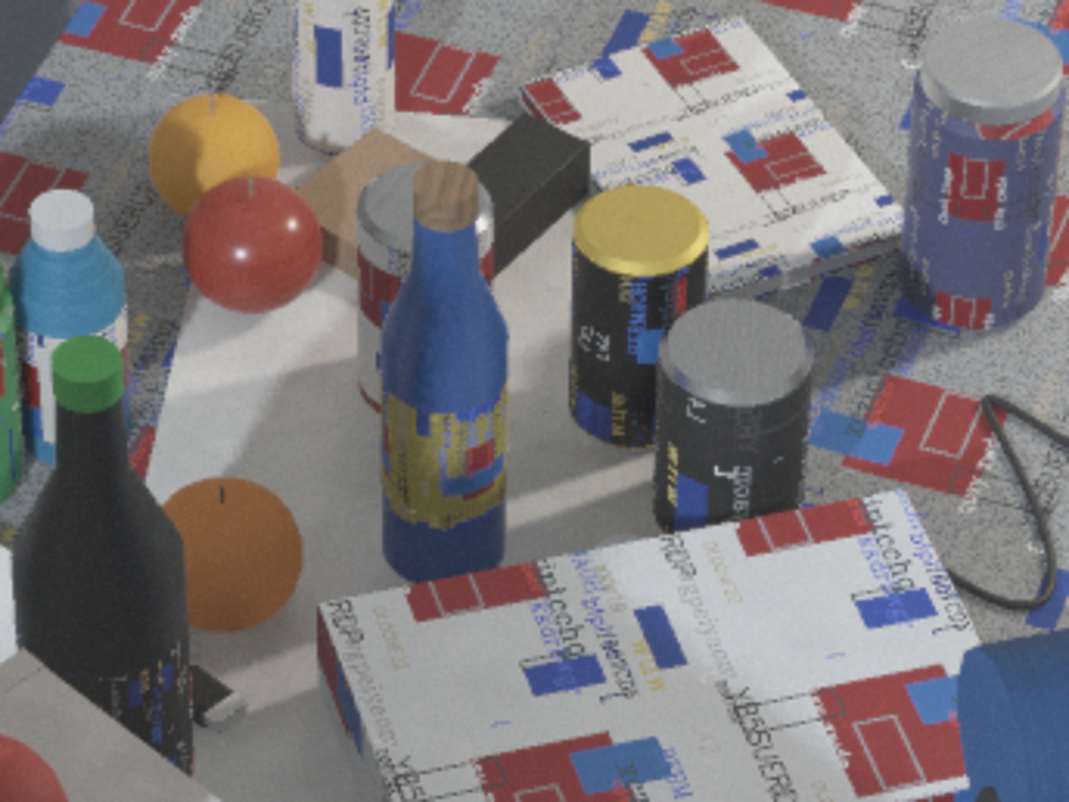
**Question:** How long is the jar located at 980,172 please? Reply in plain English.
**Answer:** Approximately 0.5 feet.

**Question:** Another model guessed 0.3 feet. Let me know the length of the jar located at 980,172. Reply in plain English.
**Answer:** About 0.5 feet, I think.

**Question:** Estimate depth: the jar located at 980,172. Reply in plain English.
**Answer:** The camera is 9 feet from the jar located at 980,172.

